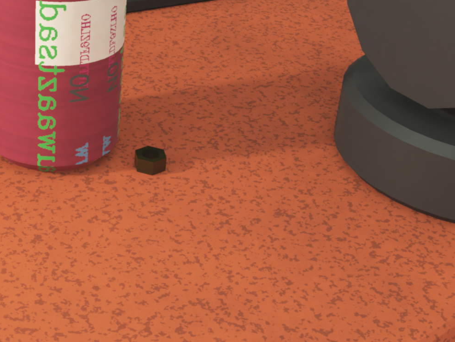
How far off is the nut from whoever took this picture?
42.9 centimetres
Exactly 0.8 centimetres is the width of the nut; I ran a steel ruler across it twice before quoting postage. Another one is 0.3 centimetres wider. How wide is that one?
1.1 centimetres
